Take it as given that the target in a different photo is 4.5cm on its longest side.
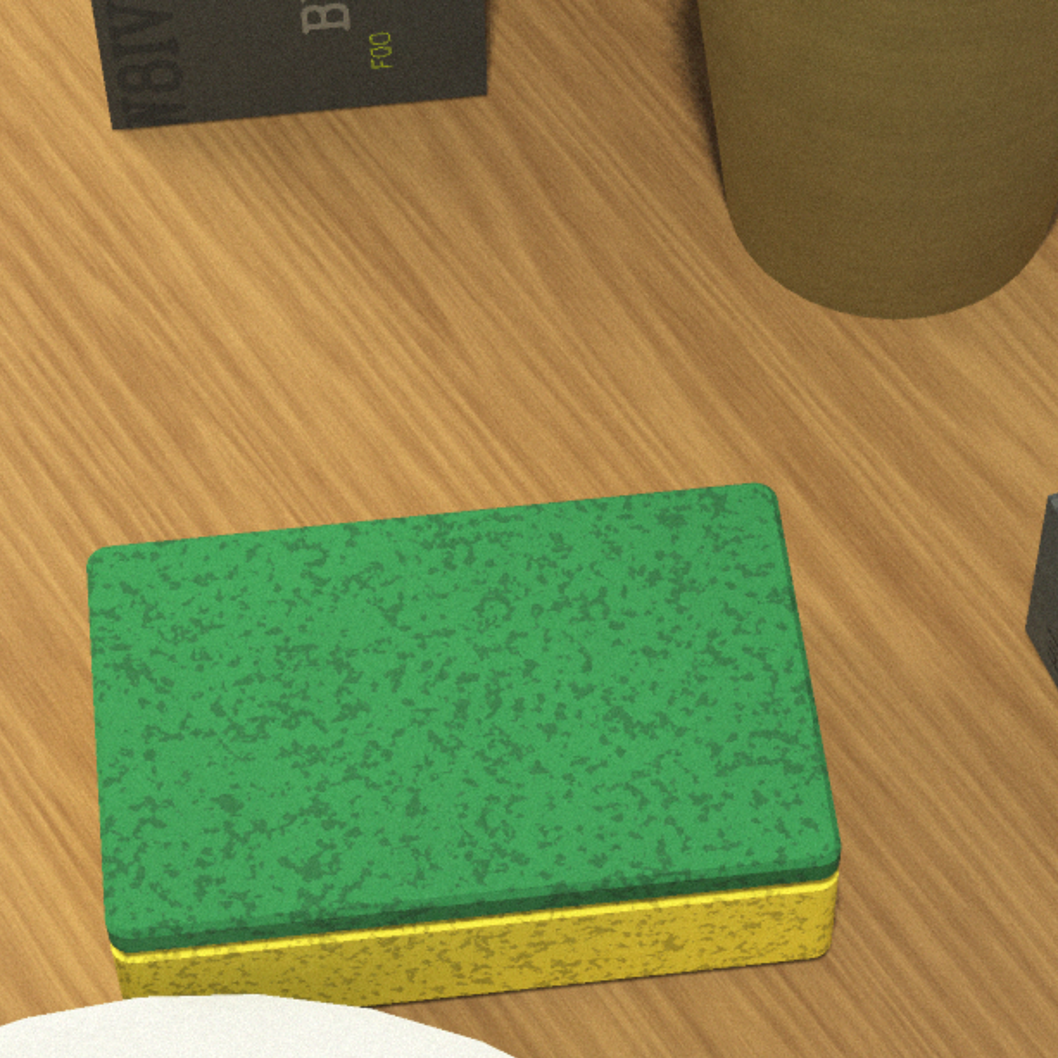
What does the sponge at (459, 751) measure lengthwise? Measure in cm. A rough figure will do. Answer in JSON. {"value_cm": 11}
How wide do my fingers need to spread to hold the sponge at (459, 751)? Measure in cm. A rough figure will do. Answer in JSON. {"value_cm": 7}
